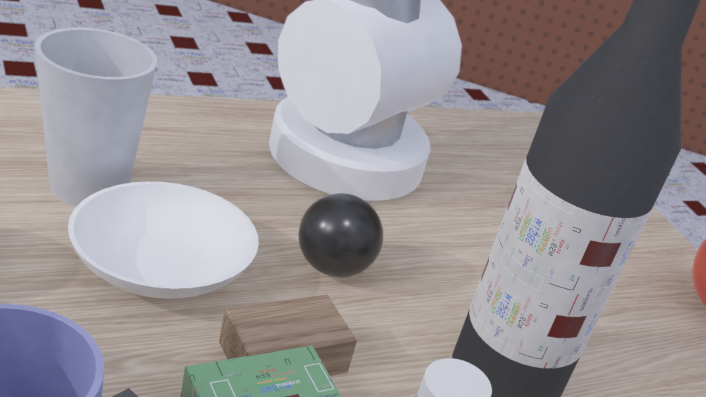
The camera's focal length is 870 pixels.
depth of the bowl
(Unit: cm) around 56.4cm
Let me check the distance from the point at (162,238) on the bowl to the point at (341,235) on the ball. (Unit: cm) around 11.8cm
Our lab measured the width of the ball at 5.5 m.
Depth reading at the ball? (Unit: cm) around 55.5cm
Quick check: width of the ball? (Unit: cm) That 5.5 m doesn't fit this picture. I'd estimate 5.5cm.
